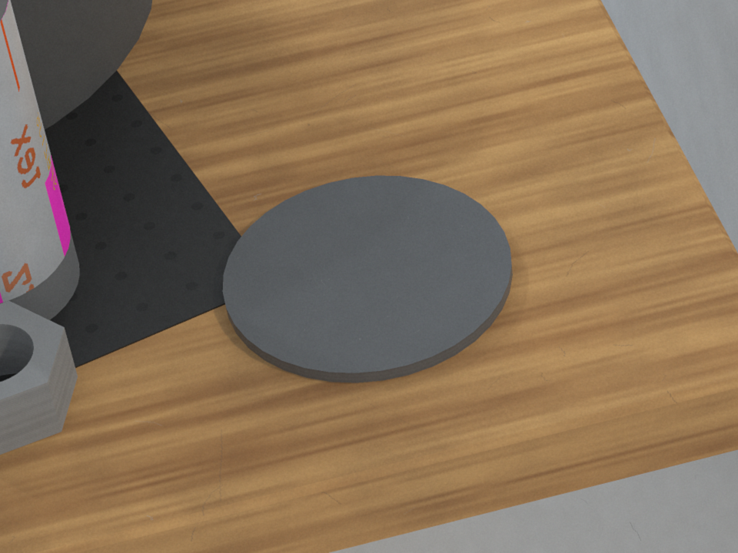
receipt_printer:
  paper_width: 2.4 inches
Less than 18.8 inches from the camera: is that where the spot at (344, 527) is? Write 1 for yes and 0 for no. 0
